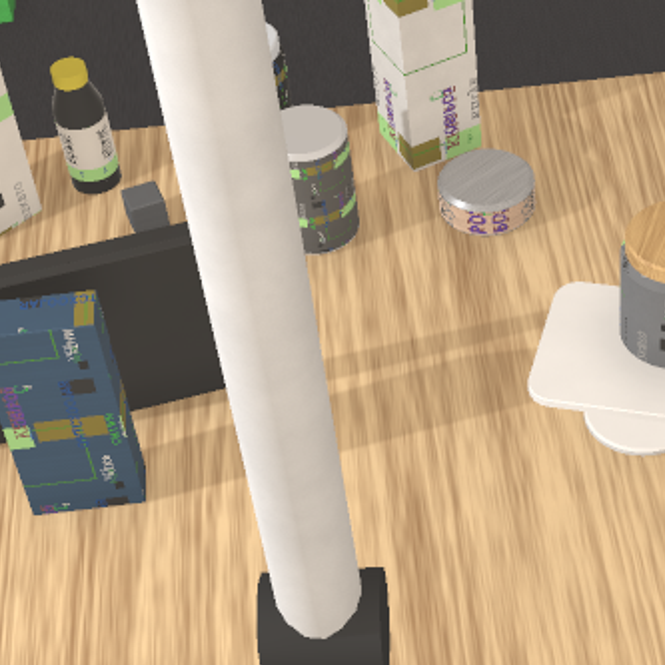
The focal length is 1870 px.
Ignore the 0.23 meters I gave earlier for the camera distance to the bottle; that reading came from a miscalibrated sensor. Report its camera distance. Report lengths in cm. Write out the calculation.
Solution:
Real span: about 12.6 cm
Endpoints: (65, 58), (99, 191)
Span in the image = sqrt((99 - 65)^2 + (191 - 58)^2) = 137 px
Depth = focal length * real span / span in the image = 1870 * 12.6 / 137 = 172.0 cm
